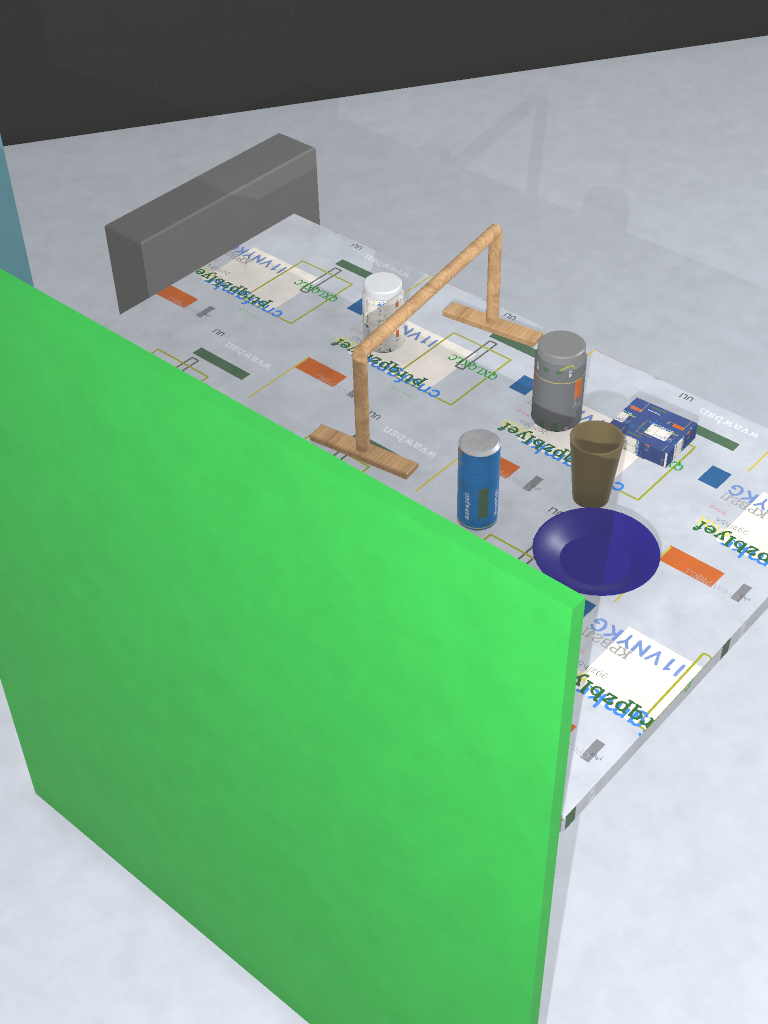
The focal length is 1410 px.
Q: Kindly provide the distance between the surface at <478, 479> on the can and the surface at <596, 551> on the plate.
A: I'd say 0.18 m.
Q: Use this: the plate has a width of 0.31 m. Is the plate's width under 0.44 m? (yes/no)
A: Yes.
